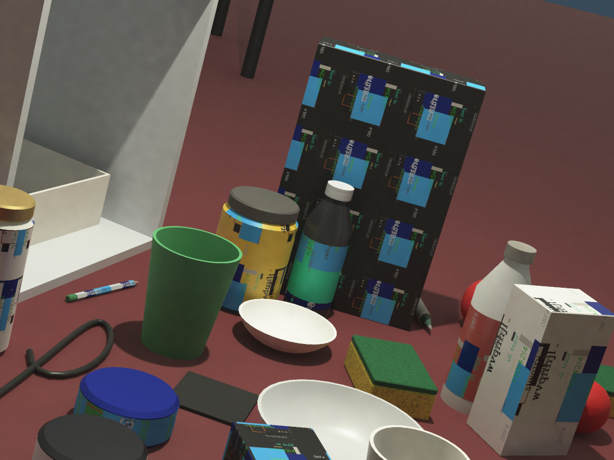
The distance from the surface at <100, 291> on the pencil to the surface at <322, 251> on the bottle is 9.6 inches.
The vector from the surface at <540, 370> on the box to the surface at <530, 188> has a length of 44.9 inches.
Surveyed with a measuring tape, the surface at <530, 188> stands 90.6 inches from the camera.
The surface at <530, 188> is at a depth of 90.6 inches.
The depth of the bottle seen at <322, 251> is 54.6 inches.
